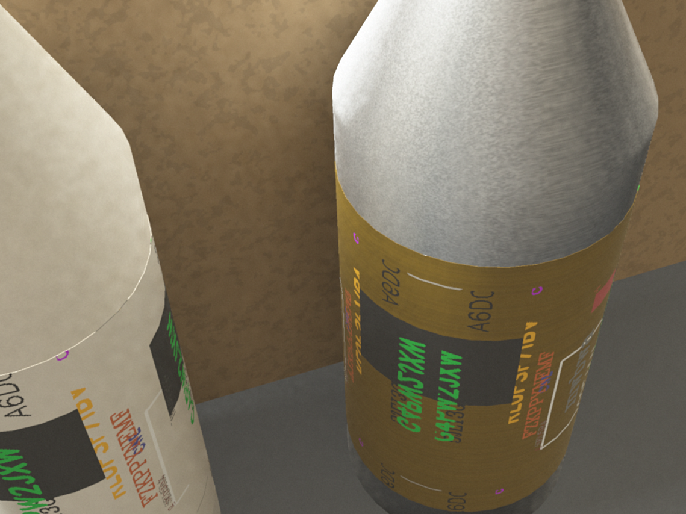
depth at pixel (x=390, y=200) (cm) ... 18.3
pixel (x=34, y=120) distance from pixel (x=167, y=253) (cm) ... 10
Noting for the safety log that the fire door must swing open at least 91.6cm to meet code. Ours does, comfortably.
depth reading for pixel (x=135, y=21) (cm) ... 20.1
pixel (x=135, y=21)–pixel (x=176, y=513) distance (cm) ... 11.7
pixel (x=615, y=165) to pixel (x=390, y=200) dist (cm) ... 4.3
